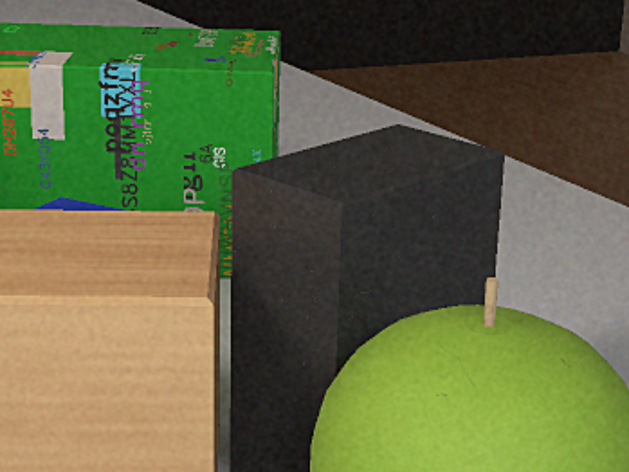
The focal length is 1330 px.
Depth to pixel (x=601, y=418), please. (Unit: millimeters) 264mm
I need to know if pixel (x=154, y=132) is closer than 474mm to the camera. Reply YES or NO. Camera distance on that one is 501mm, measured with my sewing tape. NO
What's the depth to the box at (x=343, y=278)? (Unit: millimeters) 328mm
